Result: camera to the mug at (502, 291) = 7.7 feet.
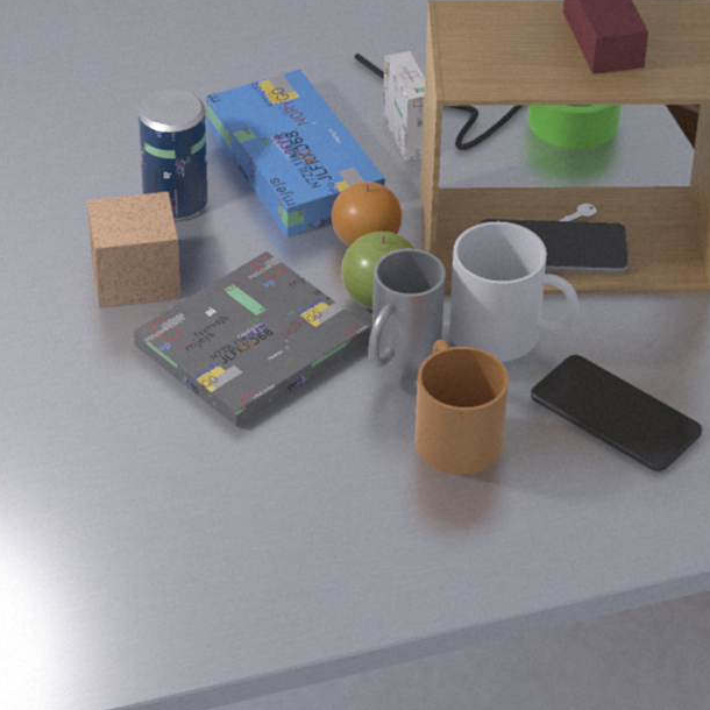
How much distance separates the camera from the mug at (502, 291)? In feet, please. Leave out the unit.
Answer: 7.7
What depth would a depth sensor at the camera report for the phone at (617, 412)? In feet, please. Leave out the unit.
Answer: 7.7
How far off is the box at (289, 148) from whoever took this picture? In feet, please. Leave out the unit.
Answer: 8.4
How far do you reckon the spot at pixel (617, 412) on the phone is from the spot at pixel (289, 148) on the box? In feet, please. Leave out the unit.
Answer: 1.5
